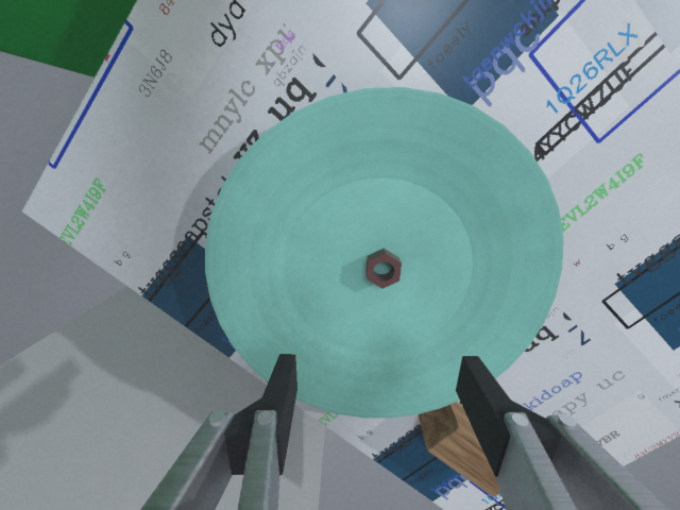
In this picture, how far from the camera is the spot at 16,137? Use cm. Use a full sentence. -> Measured from the camera, the spot at 16,137 is 112.7 centimeters away.
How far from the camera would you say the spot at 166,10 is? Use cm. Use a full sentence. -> The distance from the camera to the spot at 166,10 is 19.6 centimeters.
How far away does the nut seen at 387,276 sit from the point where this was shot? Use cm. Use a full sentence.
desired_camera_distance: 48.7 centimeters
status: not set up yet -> The nut seen at 387,276 is at a depth of 24.1 centimeters.
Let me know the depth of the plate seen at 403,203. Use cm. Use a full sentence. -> The plate seen at 403,203 is at a depth of 22.8 centimeters.
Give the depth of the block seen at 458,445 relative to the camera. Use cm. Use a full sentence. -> The block seen at 458,445 sits 26.2 centimeters from the camera.
